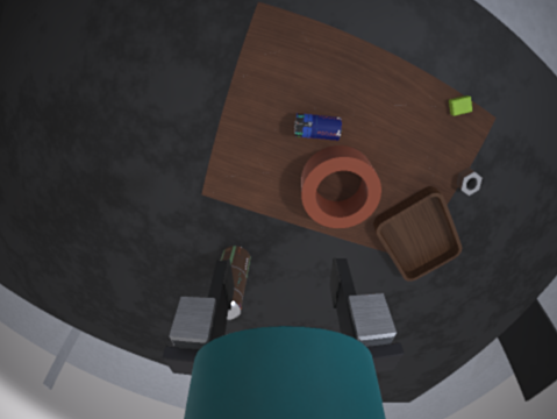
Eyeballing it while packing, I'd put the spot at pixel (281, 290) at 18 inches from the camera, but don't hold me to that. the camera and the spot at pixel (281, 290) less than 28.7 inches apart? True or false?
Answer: True.
